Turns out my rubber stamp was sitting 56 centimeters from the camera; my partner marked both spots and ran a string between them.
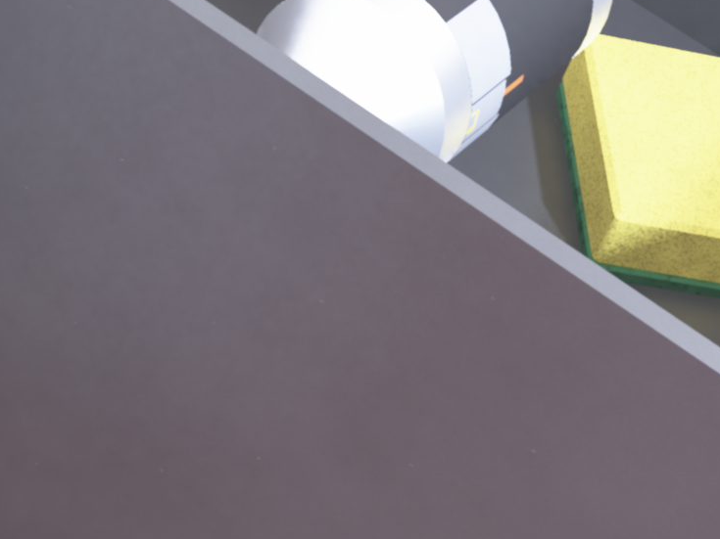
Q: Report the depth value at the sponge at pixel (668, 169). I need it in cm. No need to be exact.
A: 72 centimeters
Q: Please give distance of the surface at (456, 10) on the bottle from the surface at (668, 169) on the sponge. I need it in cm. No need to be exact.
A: 14 centimeters
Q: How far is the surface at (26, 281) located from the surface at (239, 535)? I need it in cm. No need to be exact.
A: 7 centimeters
